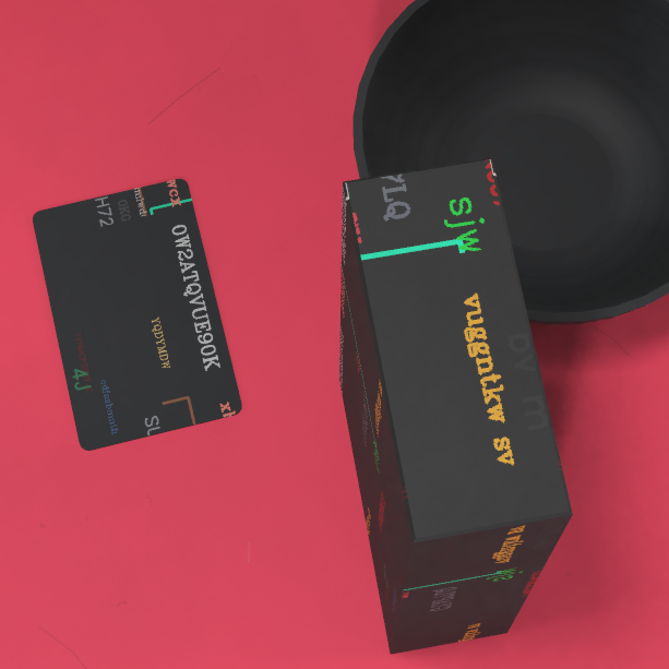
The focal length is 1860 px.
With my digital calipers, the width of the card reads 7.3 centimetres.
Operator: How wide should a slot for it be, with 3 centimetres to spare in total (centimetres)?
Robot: 10.3 centimetres
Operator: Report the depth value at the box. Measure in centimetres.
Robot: 58.5 centimetres
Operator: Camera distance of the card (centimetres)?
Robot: 83.5 centimetres
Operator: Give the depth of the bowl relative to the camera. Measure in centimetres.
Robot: 86.7 centimetres
